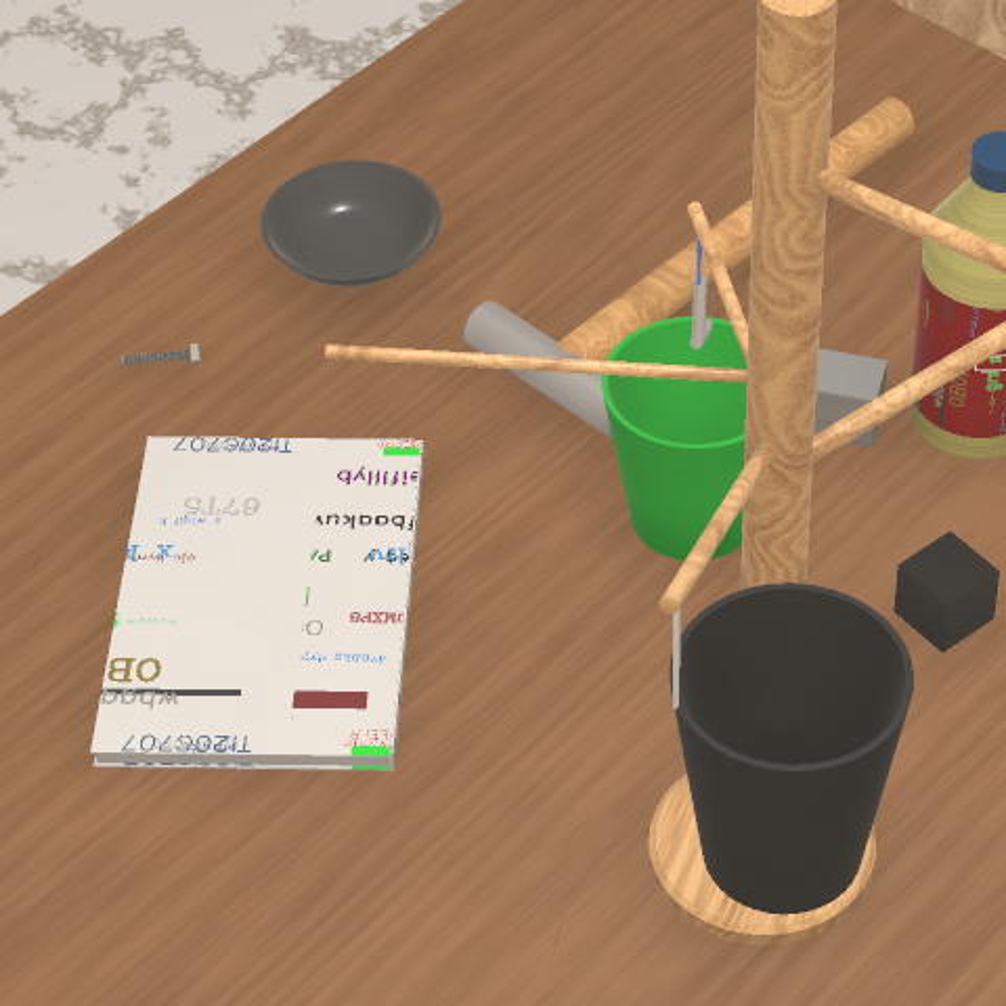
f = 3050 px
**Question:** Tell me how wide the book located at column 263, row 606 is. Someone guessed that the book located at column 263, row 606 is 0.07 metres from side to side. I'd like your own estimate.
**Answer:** Roughly 0.14 metres.

